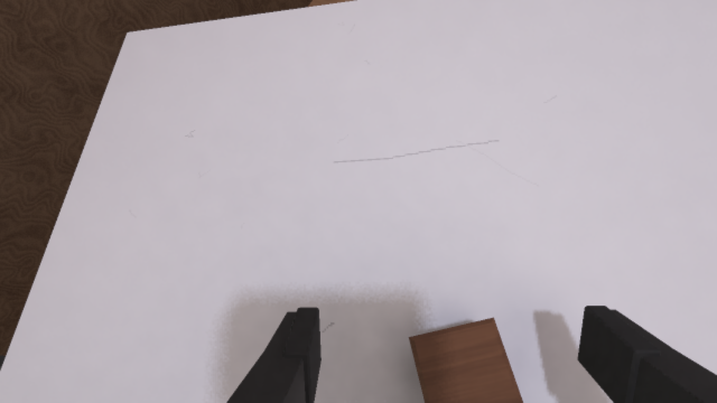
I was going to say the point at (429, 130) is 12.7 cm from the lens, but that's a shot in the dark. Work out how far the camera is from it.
17.7 cm
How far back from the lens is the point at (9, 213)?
45.7 cm
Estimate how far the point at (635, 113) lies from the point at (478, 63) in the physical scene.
7 cm
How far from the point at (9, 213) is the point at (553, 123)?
57.6 cm
